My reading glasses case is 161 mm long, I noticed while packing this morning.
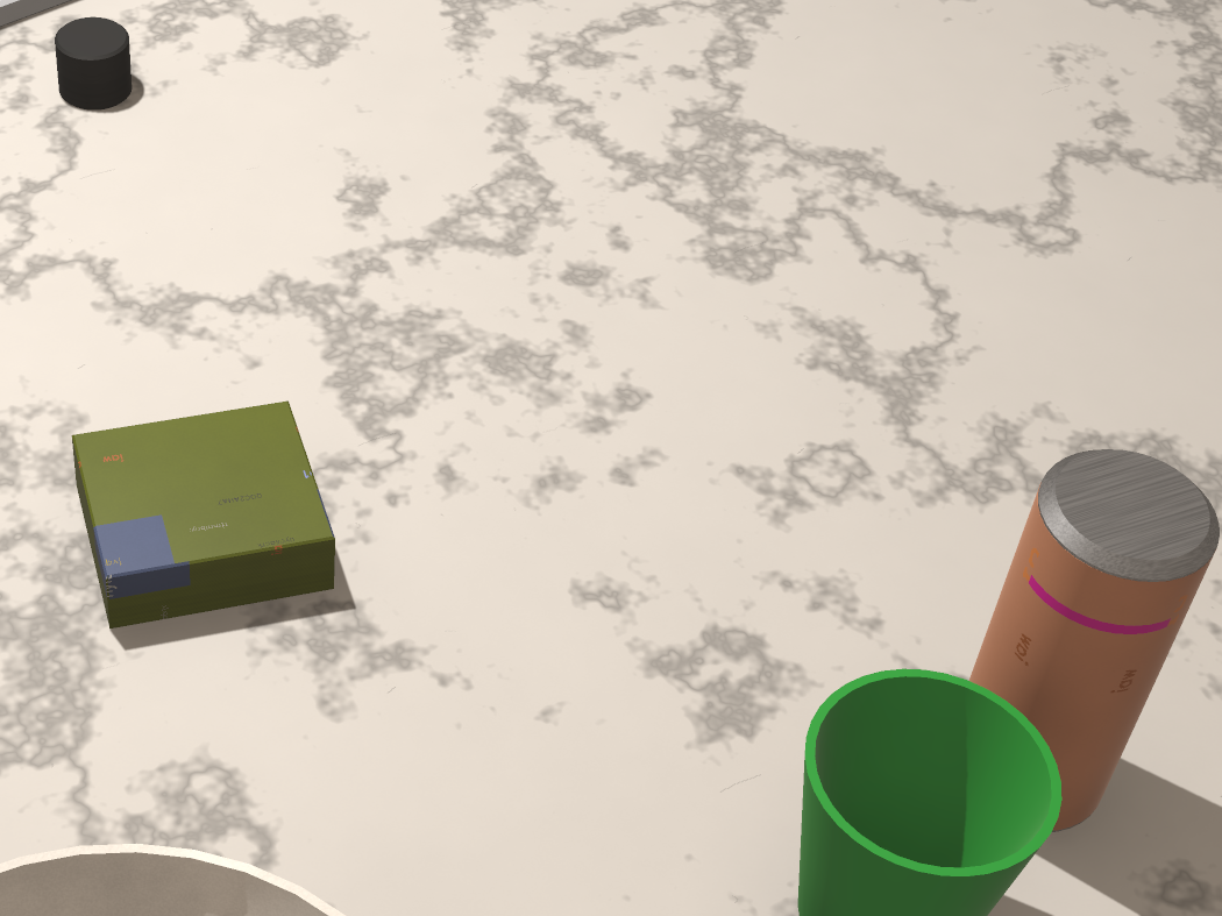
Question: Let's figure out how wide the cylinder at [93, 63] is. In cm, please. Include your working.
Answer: Distance ≈ 95.9 cm
Edges: (57, 65), (129, 61)
Size in the image = √((129 - 57)² + (65 - 61)²) = 72 px
Focal length ≈ 2160 px
Real size = distance × size in the image / focal length = 95.9 × 72 / 2160 = 3.2 cm
